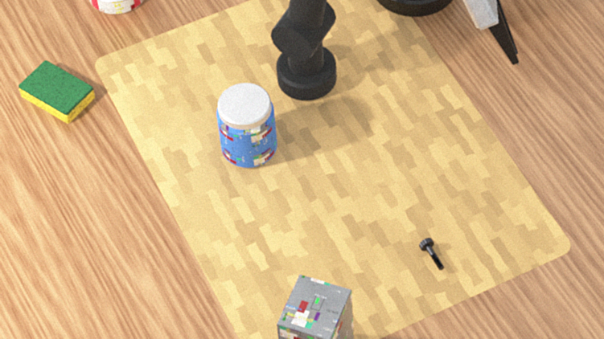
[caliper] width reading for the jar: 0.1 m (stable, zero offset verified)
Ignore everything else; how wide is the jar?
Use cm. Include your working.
Real span = 10.0 cm (as stated)
Answer: 10.0 cm
